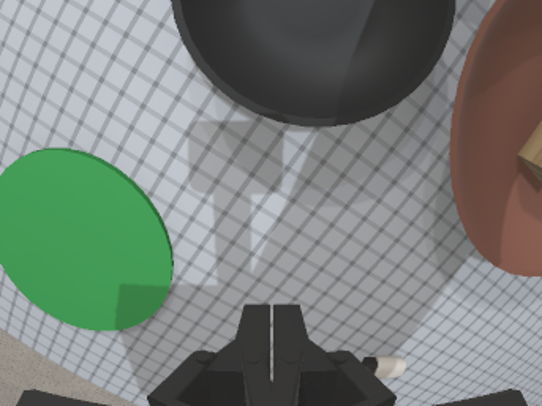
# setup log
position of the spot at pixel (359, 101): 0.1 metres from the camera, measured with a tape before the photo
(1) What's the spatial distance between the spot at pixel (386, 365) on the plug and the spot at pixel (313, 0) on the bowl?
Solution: Around 0.148 metres.
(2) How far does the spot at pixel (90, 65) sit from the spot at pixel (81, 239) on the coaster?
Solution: Around 0.063 metres.
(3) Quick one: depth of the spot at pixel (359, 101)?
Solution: 0.1 metres.
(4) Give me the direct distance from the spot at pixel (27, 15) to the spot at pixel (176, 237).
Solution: Around 0.095 metres.
